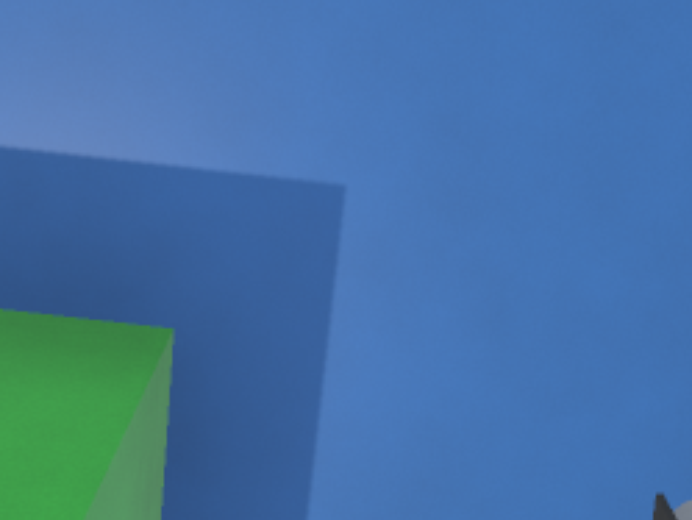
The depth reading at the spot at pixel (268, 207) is 19.5 centimeters.
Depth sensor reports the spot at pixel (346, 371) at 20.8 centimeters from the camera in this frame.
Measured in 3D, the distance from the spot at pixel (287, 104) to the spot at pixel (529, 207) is 5.5 centimeters.
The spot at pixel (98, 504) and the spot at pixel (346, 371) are 7.2 centimeters apart.
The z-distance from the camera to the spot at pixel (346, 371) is 20.8 centimeters.
